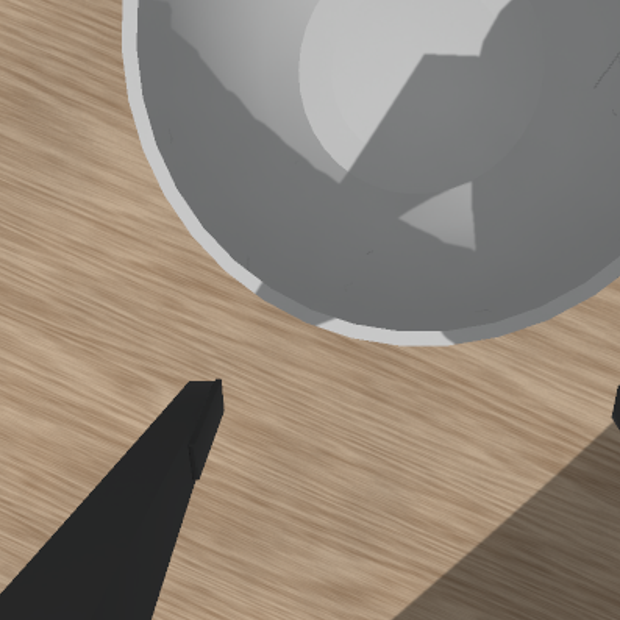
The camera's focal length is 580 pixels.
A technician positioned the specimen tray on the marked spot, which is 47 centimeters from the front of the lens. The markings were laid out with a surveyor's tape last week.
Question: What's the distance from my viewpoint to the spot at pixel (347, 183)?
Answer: 14 centimeters

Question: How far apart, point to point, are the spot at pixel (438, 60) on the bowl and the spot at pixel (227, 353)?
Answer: 10 centimeters

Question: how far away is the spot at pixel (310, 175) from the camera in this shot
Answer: 14 centimeters

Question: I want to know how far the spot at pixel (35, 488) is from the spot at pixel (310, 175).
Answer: 14 centimeters

